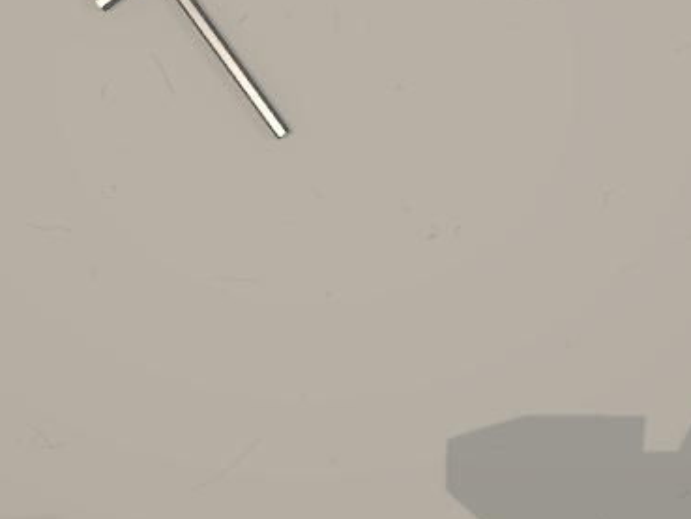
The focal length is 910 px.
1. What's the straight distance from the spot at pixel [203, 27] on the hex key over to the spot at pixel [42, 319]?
About 3.4 in.
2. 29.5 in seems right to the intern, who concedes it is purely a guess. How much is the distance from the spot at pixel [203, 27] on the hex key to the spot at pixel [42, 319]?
About 3.4 in.
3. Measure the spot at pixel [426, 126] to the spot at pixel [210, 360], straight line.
About 3.2 in.
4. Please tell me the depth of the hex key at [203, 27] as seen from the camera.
About 8.6 in.
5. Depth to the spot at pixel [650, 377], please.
About 9.1 in.
